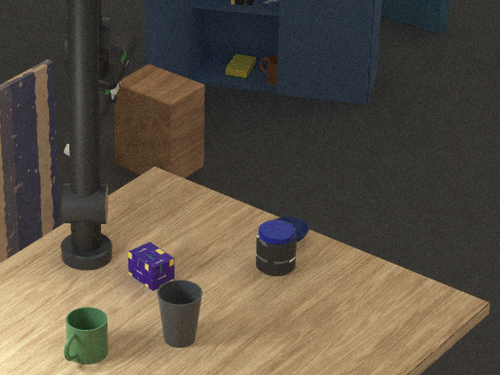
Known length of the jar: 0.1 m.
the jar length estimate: 0.1 m
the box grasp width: 0.1 m
